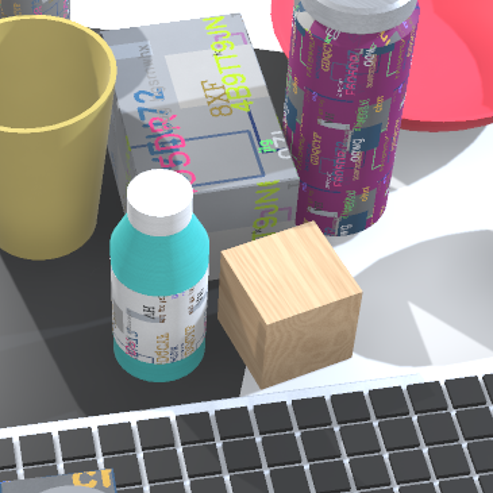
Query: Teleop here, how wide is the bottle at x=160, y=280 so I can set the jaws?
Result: 4.5 centimeters
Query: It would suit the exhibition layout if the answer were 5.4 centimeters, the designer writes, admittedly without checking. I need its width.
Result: 4.5 centimeters
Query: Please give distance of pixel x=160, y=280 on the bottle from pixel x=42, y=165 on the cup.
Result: 9.3 centimeters
